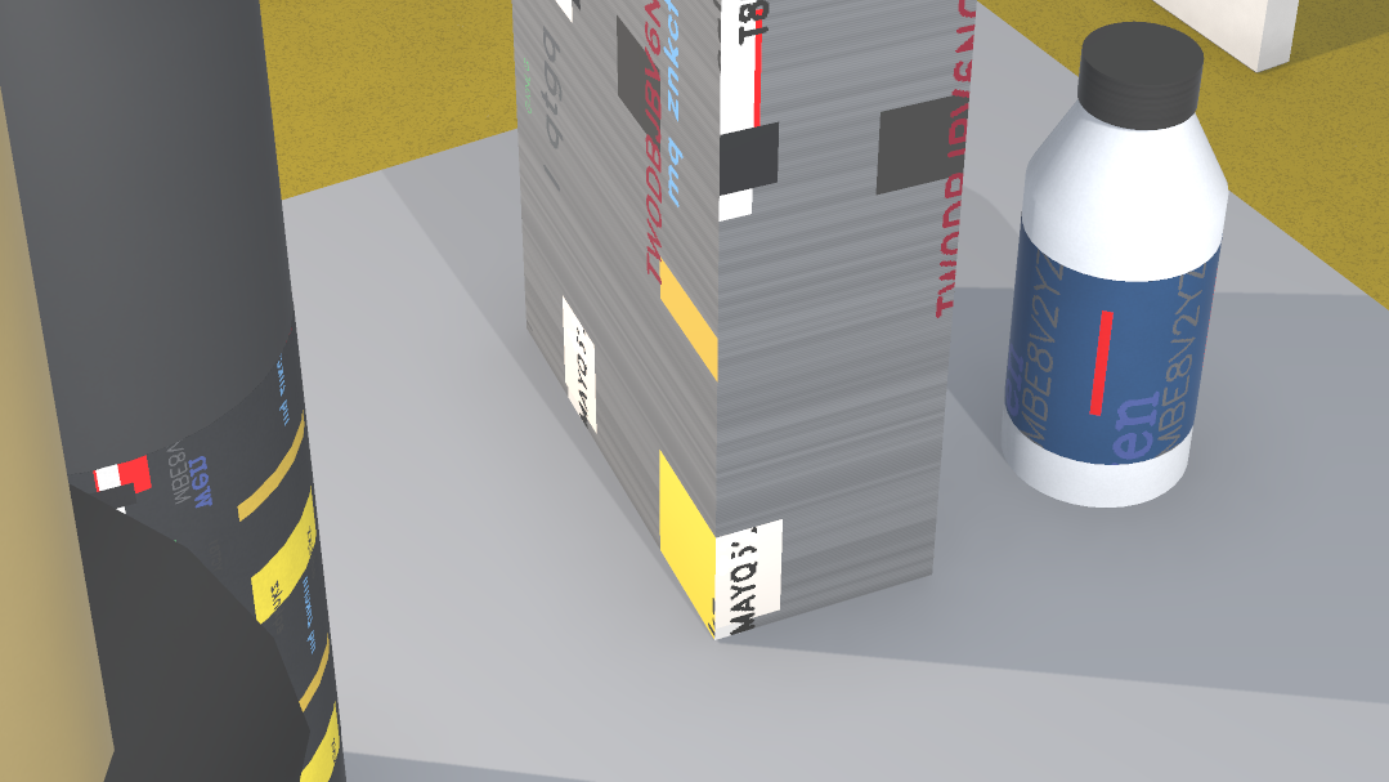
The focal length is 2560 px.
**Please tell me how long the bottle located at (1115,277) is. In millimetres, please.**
132

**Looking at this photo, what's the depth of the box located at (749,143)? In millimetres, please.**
552

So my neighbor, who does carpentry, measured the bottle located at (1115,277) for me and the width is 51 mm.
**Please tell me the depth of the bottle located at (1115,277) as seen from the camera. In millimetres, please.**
643

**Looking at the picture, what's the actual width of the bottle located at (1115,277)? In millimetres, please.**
51

